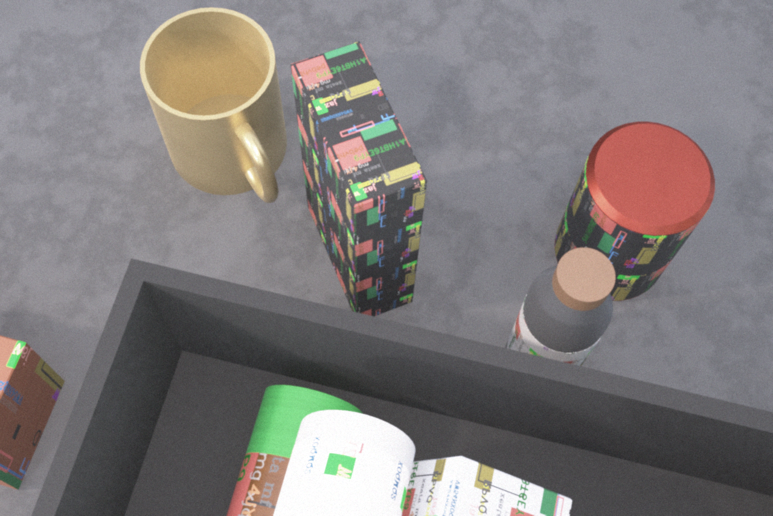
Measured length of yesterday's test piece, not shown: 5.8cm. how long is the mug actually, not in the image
12.4cm.
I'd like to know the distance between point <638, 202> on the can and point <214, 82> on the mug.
30.7cm.
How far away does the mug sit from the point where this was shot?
67.4cm.
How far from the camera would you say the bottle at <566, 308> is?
50.4cm.
